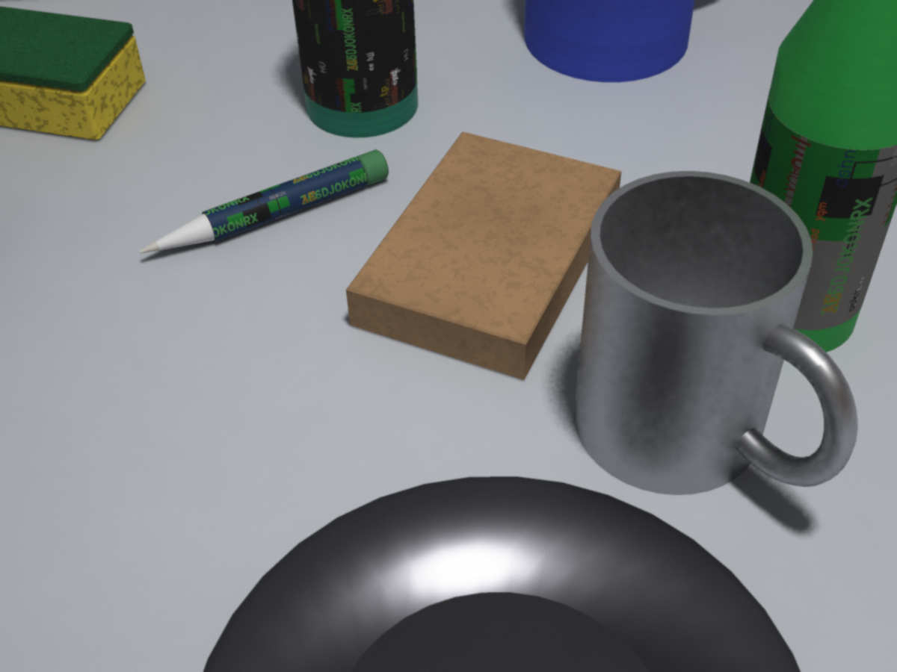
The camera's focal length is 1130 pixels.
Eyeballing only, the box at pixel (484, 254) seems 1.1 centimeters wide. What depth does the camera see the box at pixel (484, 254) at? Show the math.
True size ≈ 8.0 cm
Opposite edges: (402, 212), (574, 285)
Size in pixels = √((574 − 402)² + (285 − 212)²) = 187 px
Depth = focal length × true size ÷ size in pixels = 1130 × 8.0 ÷ 187 = 48.3 cm
